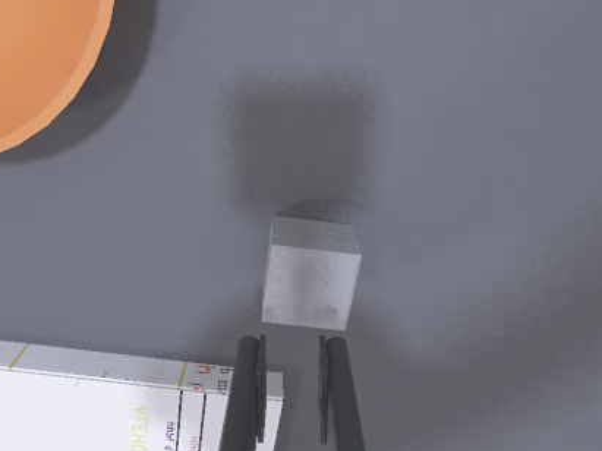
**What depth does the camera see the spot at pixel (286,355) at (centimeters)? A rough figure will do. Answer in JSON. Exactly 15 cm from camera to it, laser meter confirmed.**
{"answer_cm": 15}

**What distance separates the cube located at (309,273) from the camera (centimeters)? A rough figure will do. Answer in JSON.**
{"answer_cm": 12}

